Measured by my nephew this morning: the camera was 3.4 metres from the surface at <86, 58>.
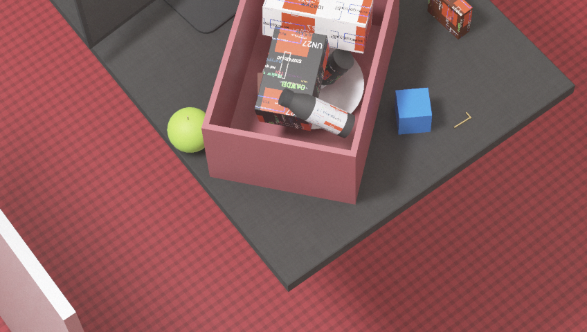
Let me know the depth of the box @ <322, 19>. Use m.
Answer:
~2.26 metres
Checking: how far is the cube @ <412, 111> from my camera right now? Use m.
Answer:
~2.29 metres
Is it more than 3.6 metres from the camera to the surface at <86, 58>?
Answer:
no
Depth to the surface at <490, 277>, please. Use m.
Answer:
~3.1 metres
